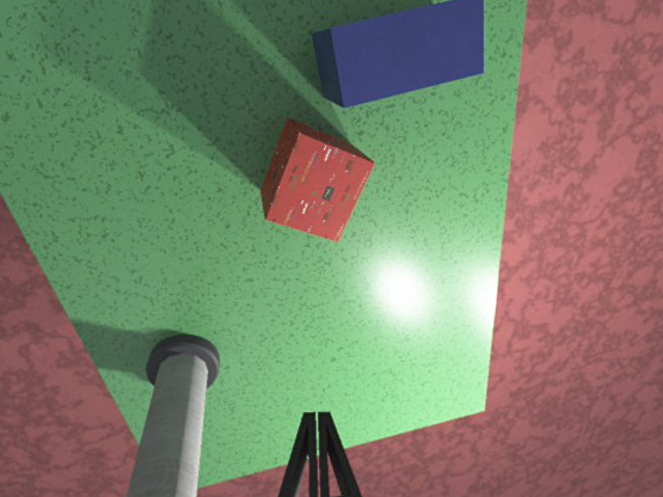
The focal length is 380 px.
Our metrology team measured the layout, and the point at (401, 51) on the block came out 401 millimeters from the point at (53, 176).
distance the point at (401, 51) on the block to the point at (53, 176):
401 millimeters
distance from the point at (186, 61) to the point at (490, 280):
543 millimeters
